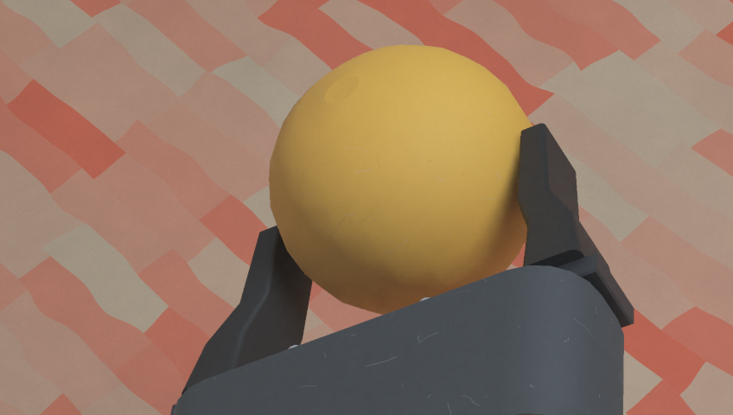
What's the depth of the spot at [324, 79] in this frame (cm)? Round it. 56 cm.
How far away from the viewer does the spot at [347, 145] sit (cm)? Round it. 54 cm.
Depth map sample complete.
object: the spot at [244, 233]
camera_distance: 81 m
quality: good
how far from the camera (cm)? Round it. 81 m can't be right. It looks like about 81 cm.
